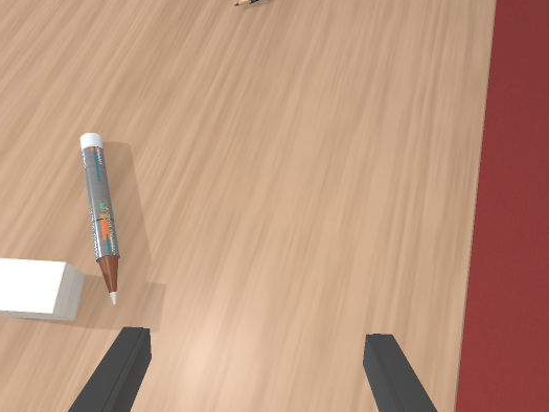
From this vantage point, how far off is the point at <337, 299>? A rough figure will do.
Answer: approx. 28 cm
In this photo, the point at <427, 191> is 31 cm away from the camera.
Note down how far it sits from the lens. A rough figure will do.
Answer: 31 cm
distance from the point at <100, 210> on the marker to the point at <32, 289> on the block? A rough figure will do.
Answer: approx. 6 cm
